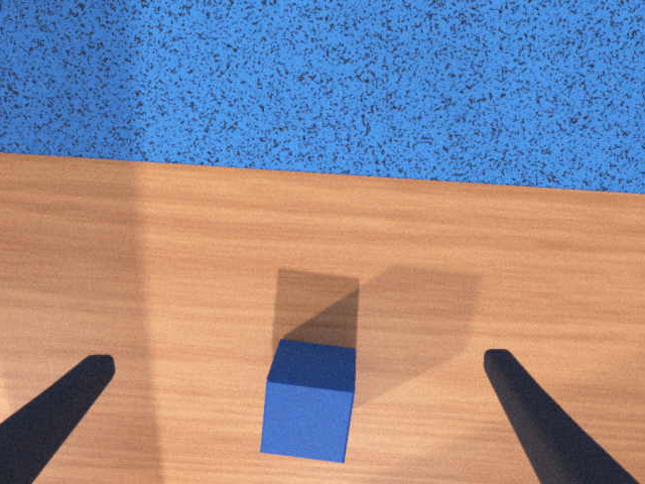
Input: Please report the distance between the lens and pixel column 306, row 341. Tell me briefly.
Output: Around 26 cm.
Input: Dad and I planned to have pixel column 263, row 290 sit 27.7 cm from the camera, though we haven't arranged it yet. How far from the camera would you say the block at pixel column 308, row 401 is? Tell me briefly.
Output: Somewhere near 22.3 cm.
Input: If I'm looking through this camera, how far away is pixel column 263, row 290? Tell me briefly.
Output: Roughly 25.4 cm.
